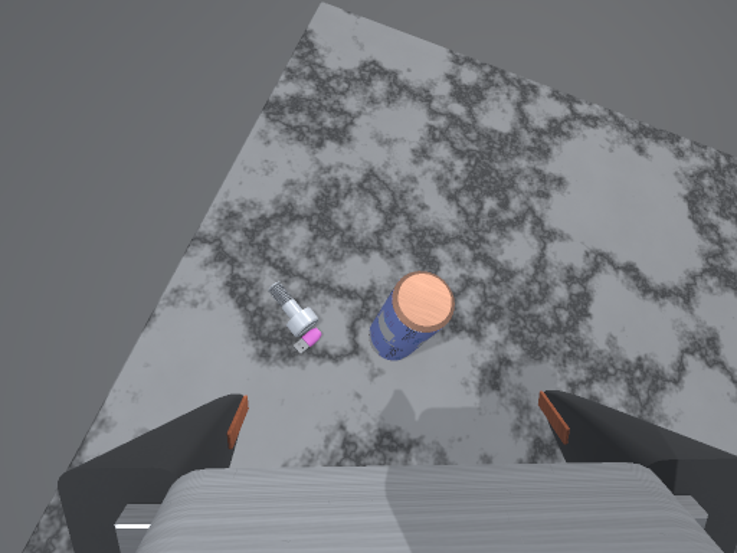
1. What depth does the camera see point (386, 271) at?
20.4 inches
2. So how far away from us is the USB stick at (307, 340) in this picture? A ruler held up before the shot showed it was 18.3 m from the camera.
I think there's been a mix-up: it looks like 18.3 inches, not 18.3 m.
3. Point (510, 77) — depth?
25.9 inches
